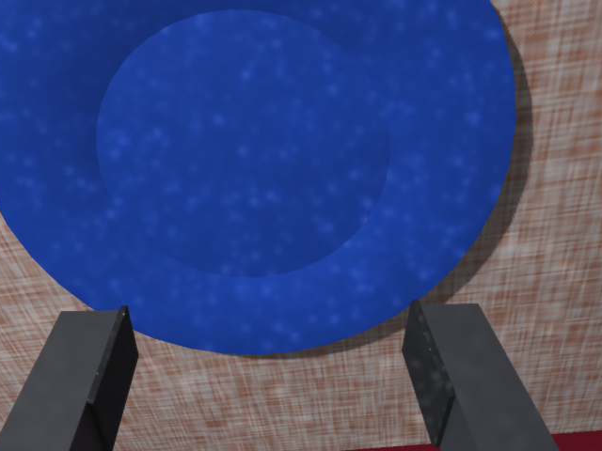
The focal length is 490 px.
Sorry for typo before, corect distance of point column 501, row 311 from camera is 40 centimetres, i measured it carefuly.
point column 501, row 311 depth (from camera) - 40 centimetres.
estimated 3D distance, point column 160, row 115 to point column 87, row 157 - 5.7 centimetres.
